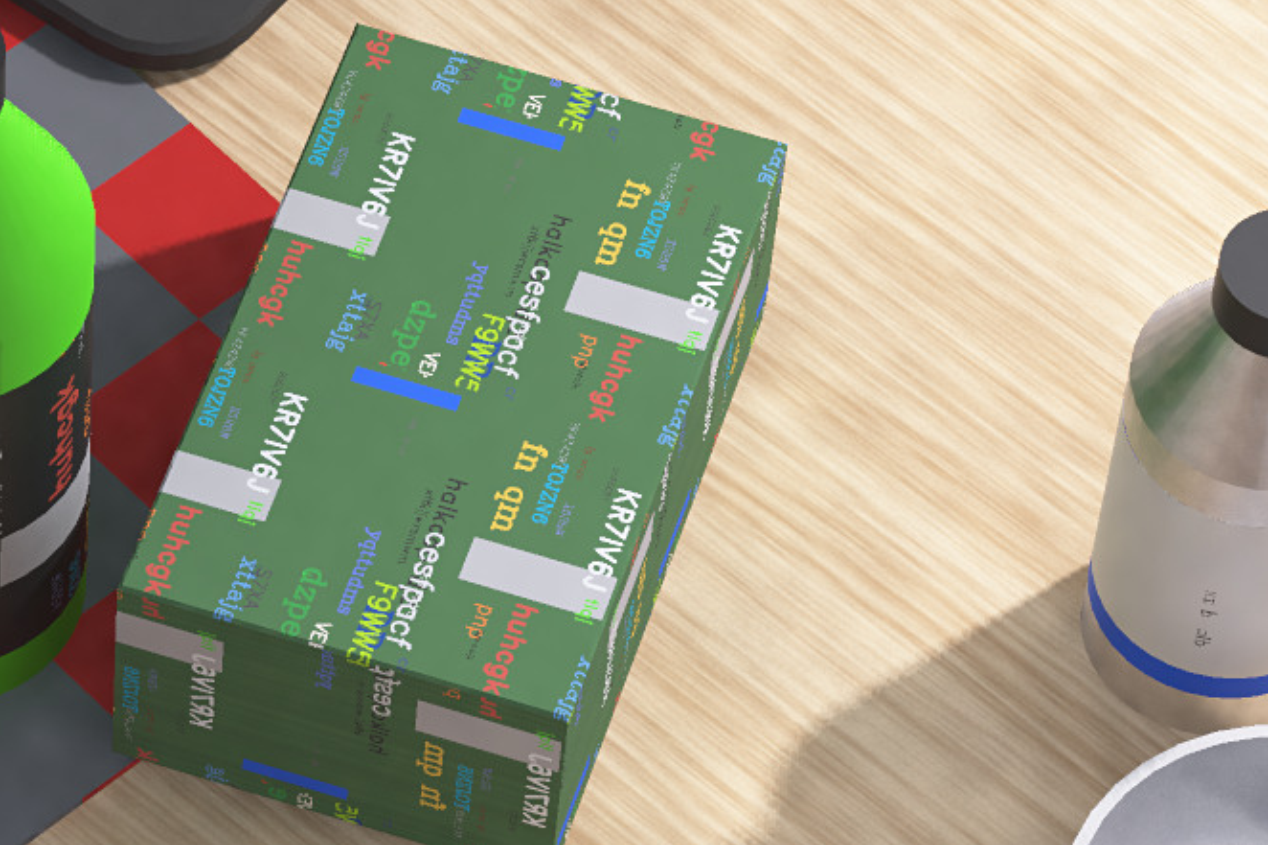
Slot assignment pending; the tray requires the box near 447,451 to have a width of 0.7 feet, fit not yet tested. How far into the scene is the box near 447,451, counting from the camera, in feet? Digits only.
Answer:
5.8
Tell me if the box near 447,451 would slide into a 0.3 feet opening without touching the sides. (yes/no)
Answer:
no
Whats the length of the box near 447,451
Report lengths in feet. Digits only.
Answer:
0.6
